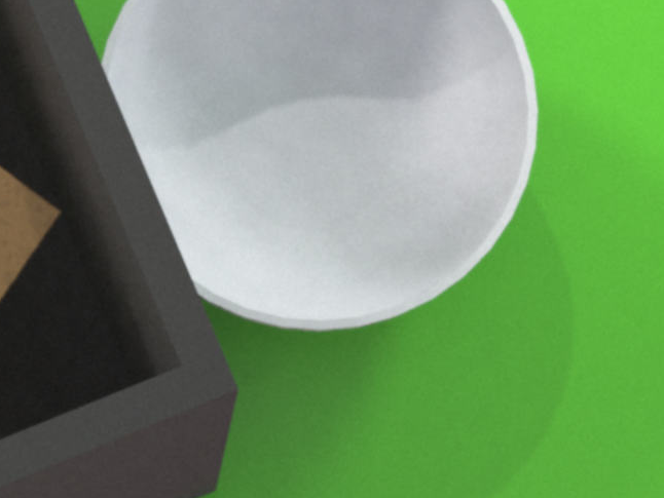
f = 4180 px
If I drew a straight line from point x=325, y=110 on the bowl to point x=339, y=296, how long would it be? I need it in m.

0.07 meters.

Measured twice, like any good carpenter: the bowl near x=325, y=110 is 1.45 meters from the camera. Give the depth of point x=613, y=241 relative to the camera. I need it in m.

1.45 meters.

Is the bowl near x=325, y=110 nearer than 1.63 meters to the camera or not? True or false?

True.

